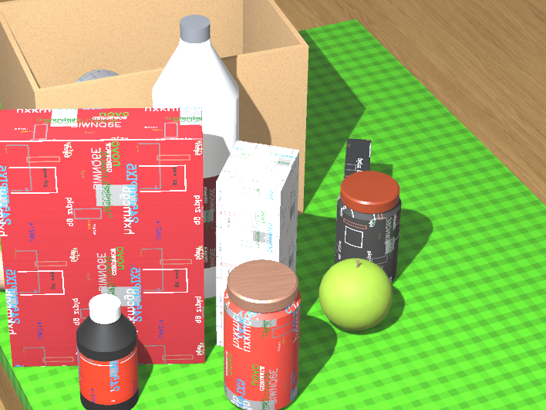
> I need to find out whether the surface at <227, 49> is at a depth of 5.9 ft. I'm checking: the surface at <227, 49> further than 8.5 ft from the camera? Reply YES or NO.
NO
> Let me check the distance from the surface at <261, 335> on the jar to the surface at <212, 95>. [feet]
around 0.8 ft
